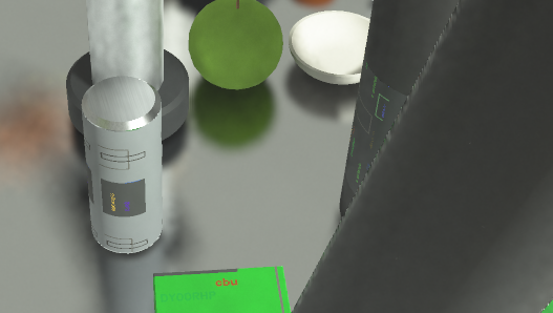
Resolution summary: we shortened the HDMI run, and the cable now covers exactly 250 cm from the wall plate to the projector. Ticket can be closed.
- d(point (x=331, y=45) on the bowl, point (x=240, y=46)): 12 cm.
